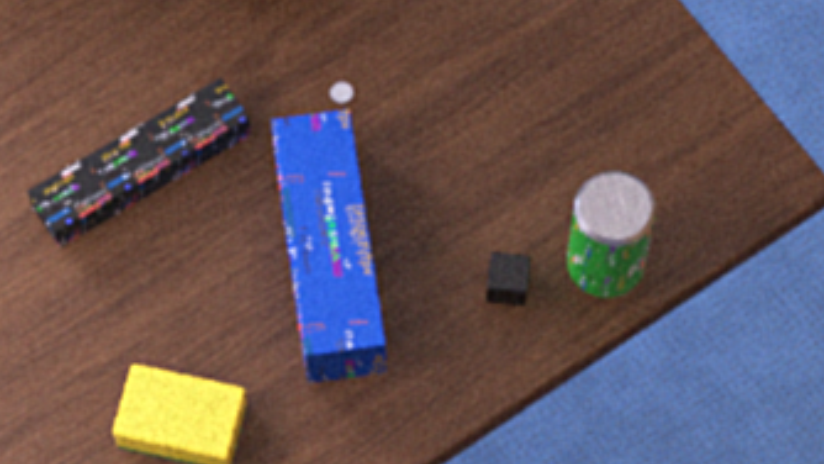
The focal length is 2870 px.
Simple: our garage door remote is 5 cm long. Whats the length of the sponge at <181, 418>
10 cm.
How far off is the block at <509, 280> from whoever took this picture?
241 cm.
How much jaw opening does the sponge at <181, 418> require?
7 cm.
